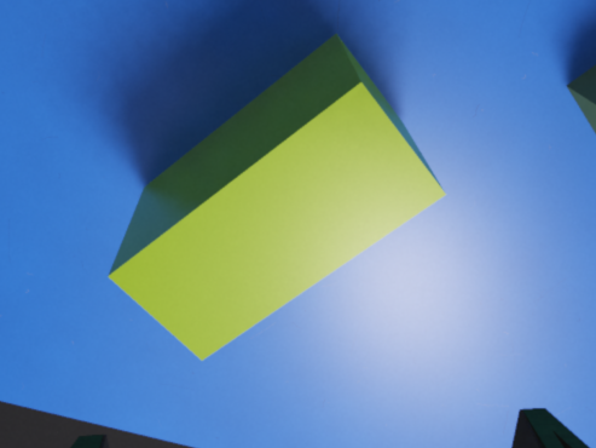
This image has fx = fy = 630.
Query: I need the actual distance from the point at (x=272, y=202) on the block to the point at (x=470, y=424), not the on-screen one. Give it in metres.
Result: 0.212 m
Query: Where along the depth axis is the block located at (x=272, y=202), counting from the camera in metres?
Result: 0.2 m
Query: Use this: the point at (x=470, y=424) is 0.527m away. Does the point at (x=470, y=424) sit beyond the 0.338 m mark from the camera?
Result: yes
